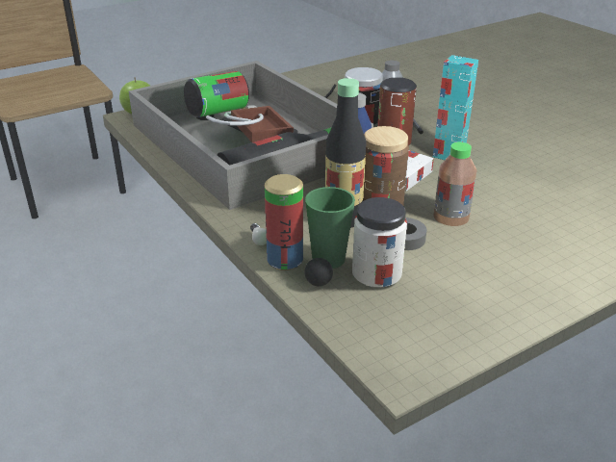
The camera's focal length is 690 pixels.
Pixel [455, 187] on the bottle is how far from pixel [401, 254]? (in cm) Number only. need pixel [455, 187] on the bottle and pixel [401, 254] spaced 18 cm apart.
17.7
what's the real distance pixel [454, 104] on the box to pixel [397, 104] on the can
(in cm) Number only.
10.4
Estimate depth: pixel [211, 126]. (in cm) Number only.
139.2
